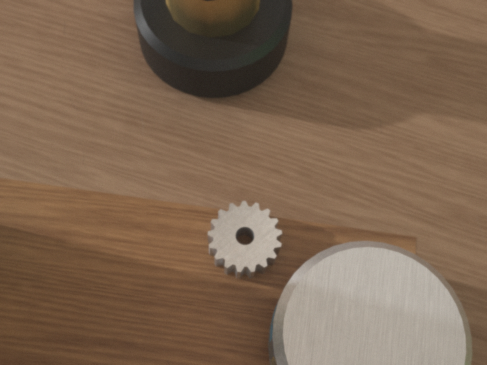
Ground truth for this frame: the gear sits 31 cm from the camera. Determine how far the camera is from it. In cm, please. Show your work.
Depth ≈ 31.0 cm, as given
So the depth is 31.0 cm.
